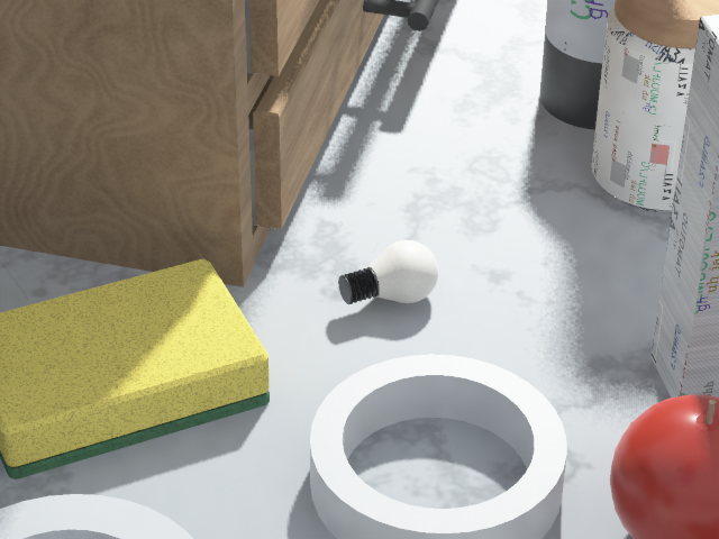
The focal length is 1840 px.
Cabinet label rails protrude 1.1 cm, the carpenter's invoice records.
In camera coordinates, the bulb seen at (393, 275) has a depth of 81.3 cm.
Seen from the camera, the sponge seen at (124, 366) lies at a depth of 75.4 cm.
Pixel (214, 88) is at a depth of 77.5 cm.
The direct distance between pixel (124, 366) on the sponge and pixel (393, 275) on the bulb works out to 13.1 cm.
